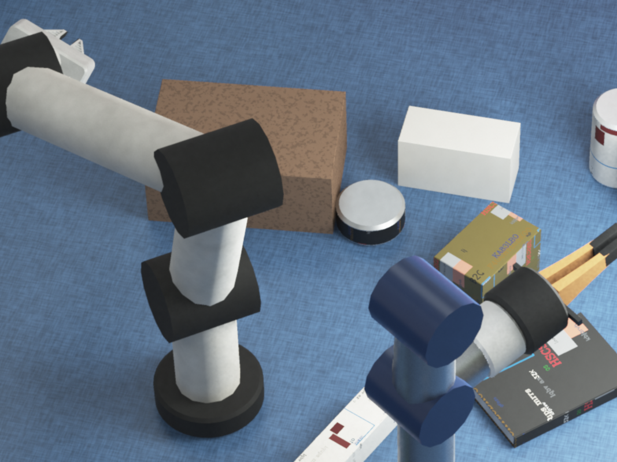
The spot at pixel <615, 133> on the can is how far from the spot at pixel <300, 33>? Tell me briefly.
About 0.49 metres, straight-line.

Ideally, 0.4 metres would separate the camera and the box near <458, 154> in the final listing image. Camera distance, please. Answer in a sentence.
It's roughly 3.57 metres from the lens.

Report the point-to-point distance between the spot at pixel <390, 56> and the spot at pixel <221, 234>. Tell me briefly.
~0.79 metres

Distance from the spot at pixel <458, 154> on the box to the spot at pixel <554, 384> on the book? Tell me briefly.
Roughly 0.34 metres in a straight line.

